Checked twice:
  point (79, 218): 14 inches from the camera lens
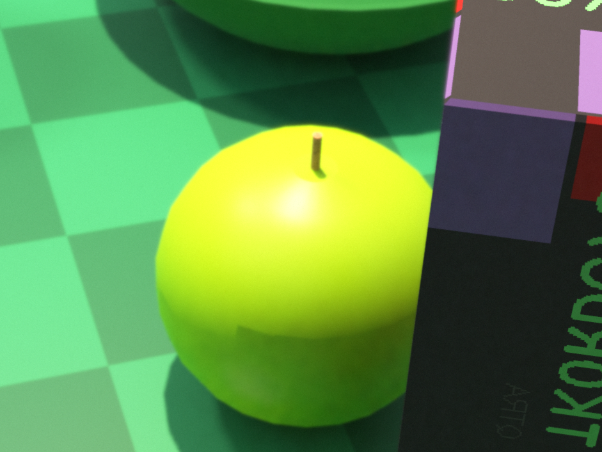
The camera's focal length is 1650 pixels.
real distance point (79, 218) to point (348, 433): 3.2 inches
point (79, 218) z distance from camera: 14 inches
